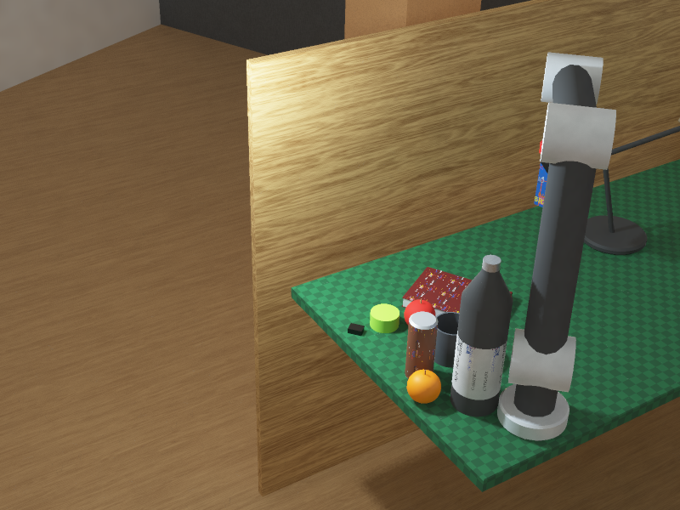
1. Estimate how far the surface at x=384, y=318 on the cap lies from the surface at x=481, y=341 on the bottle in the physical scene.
My estimate is 1.1 ft.
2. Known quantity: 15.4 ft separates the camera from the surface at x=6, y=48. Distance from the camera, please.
You said it's 15.4 ft.
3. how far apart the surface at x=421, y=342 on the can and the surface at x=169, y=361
It comes to 4.8 ft.
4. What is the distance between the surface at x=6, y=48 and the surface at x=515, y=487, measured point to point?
Straight line: 10.6 ft.
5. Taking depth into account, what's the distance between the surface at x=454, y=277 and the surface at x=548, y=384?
It comes to 1.6 ft.
